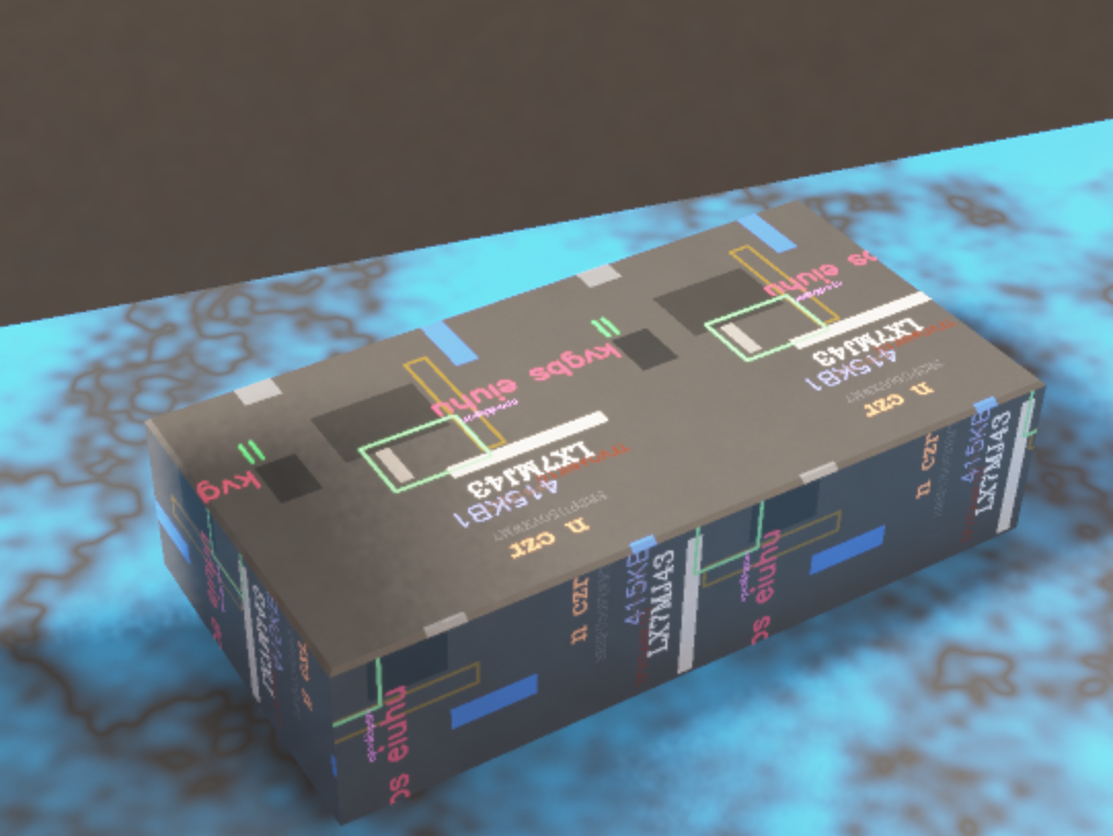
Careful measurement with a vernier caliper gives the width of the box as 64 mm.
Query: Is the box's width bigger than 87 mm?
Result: No.
